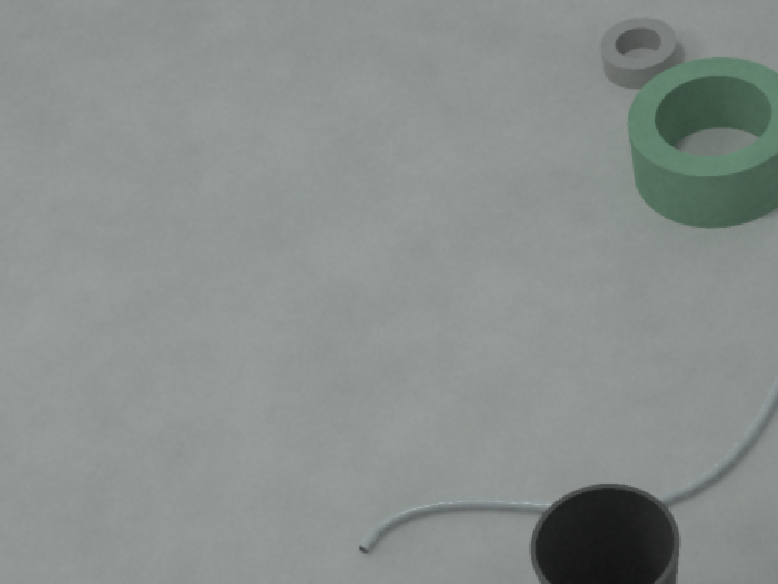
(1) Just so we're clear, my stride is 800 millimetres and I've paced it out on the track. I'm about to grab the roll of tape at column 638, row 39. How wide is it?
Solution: About 52 millimetres across.
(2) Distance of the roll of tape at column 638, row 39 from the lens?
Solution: Close to 1509 millimetres.
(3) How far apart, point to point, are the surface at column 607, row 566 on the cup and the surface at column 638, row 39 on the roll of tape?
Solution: I get 471 millimetres.
